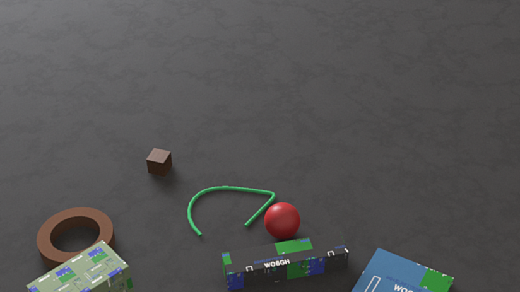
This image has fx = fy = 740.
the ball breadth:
5cm
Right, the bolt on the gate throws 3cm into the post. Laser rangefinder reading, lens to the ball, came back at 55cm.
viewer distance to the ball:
55cm
